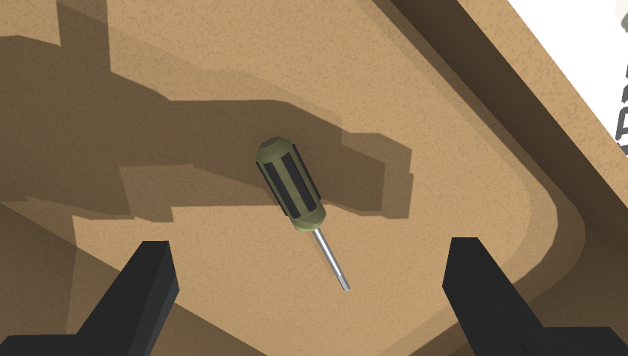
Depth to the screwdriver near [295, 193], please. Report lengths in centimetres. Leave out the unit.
13

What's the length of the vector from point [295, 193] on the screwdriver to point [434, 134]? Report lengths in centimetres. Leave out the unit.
6

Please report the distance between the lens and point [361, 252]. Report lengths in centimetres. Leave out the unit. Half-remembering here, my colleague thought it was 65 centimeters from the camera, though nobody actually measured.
16

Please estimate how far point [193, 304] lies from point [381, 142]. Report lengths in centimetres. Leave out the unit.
12

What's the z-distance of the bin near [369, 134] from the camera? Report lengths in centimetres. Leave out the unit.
14

